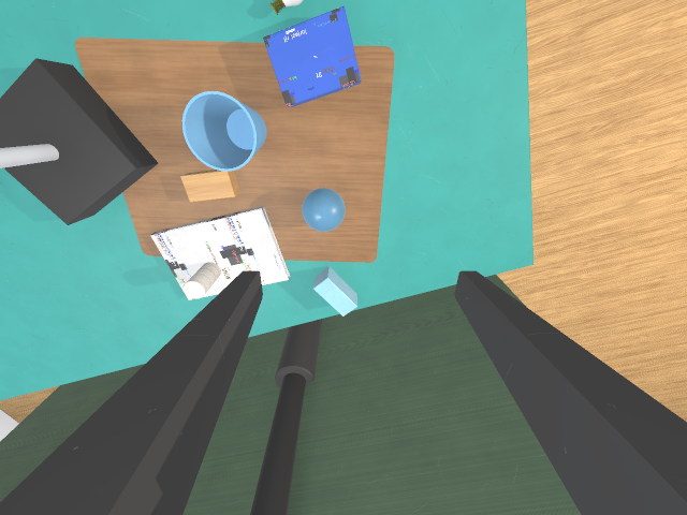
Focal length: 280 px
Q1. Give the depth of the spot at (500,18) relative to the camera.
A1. Approximately 354 mm

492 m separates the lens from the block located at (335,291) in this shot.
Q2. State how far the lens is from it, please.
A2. Roughly 492 mm. The 492 m figure must have the wrong number or unit.

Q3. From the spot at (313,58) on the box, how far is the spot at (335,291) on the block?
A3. Approximately 338 mm

